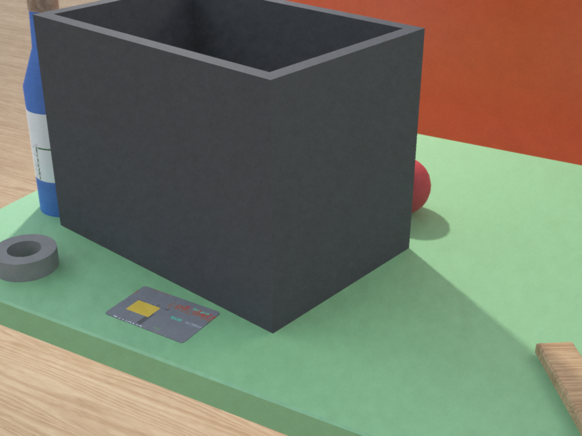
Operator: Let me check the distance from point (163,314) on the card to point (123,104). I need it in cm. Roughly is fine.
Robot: Going straight from point (163,314) on the card to point (123,104) covers 19 cm.
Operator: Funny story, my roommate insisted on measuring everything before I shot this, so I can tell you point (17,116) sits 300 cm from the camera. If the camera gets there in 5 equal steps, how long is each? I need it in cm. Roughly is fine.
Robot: Going by the figure you gave, it's 60 cm.
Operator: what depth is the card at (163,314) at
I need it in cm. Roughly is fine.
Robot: Measured from the camera, the card at (163,314) is 76 cm away.
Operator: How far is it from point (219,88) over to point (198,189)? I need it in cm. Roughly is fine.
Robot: The Euclidean distance from point (219,88) to point (198,189) measures 10 cm.
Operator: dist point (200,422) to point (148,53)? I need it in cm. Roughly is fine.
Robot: The vector from point (200,422) to point (148,53) has a length of 99 cm.
